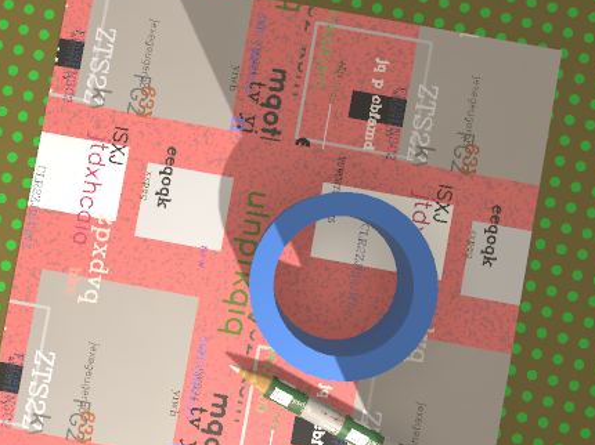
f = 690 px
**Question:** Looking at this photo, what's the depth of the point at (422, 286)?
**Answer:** Approx. 377 millimeters.

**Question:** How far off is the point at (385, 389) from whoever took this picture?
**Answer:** Approx. 426 millimeters.

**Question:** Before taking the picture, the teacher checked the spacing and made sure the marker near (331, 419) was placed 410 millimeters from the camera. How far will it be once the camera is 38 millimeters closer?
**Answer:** 372 millimeters.

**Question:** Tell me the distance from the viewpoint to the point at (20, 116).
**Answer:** Approx. 411 millimeters.

